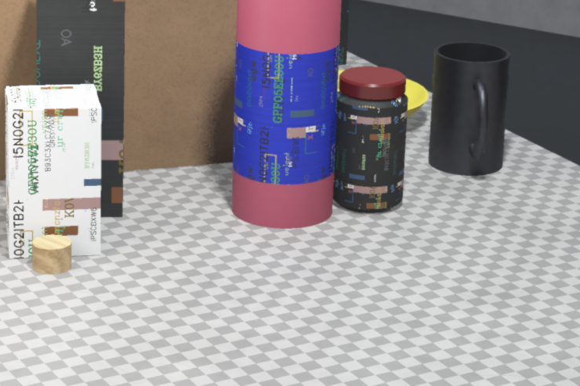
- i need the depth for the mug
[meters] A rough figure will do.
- 1.7m
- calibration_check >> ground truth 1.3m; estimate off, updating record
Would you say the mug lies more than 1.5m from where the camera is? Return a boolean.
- False
